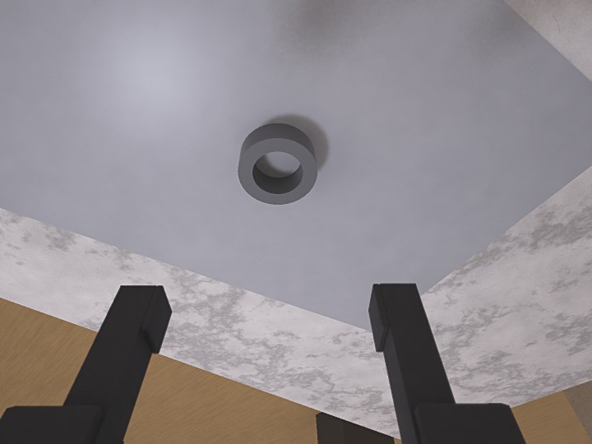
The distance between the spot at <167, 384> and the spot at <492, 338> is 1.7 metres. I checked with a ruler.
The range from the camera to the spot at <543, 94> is 0.175 metres.
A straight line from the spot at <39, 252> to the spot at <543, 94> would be 0.297 metres long.
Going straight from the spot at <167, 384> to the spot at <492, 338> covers 1.7 metres.
